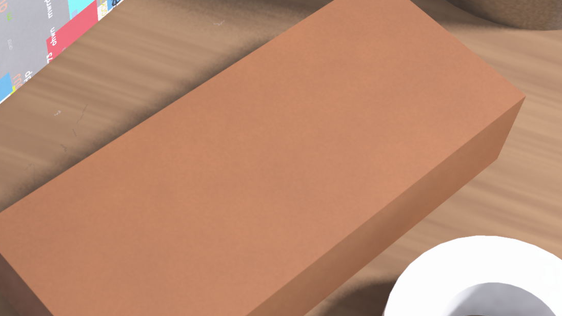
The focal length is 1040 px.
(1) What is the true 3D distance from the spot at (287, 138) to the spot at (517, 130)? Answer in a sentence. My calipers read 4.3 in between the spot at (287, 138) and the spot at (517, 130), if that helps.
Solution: Between the spot at (287, 138) and the spot at (517, 130), the distance is 4.3 in.
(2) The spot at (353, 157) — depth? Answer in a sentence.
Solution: The spot at (353, 157) is at a depth of 13.5 in.
